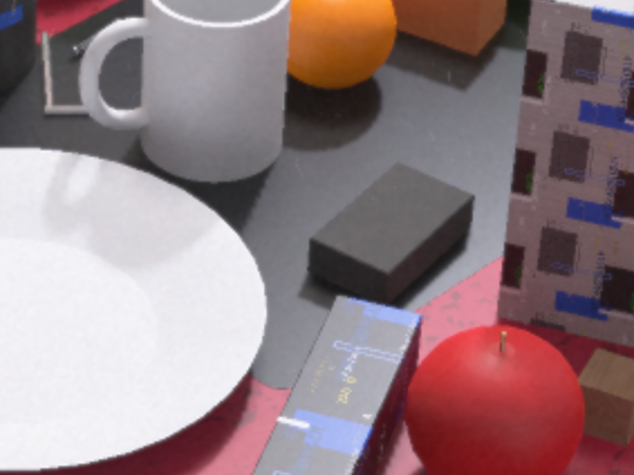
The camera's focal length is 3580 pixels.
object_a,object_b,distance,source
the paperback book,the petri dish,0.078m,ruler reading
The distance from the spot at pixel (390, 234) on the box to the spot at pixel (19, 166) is 0.19m.
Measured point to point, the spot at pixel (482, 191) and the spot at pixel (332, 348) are 0.2m apart.
